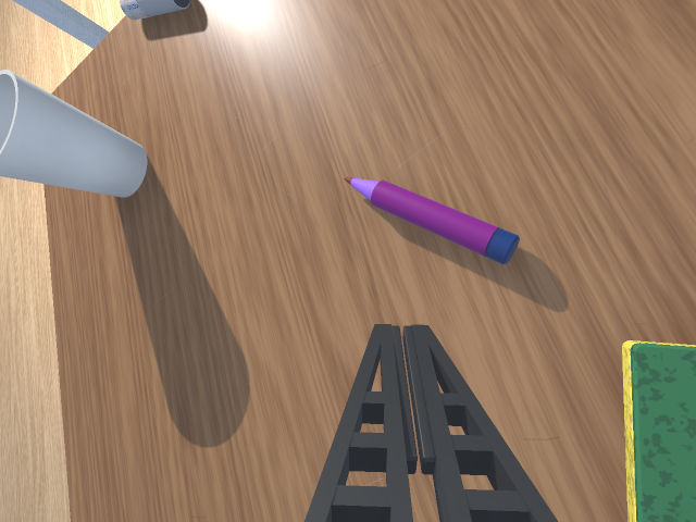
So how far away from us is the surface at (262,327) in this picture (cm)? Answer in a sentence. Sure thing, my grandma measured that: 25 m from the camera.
Roughly 24.7 cm. The 25 m figure must have the wrong number or unit.
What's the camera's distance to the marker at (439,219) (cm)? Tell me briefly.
18.7 cm.
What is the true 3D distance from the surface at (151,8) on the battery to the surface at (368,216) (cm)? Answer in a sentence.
The distance is about 28.9 cm.
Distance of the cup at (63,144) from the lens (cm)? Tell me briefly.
26.6 cm or so.
